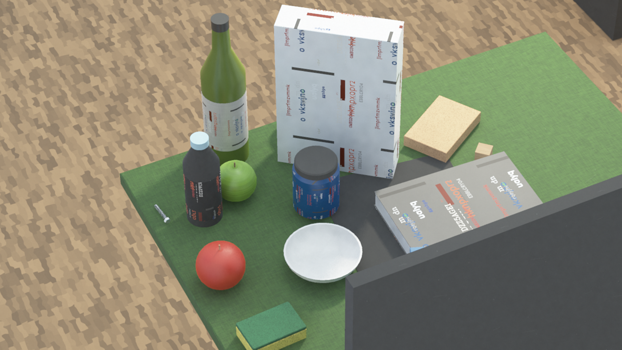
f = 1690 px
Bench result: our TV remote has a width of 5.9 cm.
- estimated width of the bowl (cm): 13
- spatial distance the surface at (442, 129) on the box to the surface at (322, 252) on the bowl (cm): 35
